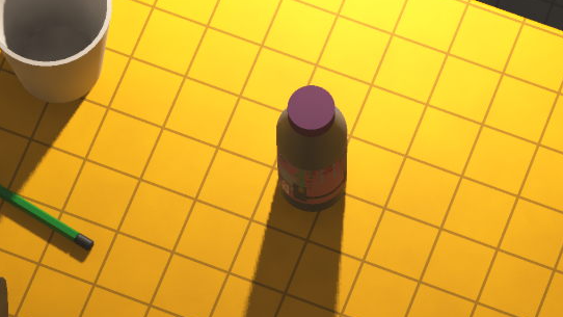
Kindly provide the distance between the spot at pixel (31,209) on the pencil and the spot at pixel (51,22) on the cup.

0.13 m

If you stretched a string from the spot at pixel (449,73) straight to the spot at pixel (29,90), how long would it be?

0.28 m

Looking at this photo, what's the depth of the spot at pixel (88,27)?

2.19 m

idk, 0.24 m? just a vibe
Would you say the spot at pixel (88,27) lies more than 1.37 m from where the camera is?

Yes

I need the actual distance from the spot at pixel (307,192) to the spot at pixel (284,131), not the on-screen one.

0.07 m

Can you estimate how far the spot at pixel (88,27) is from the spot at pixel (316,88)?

0.21 m

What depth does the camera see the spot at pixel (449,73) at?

2.19 m

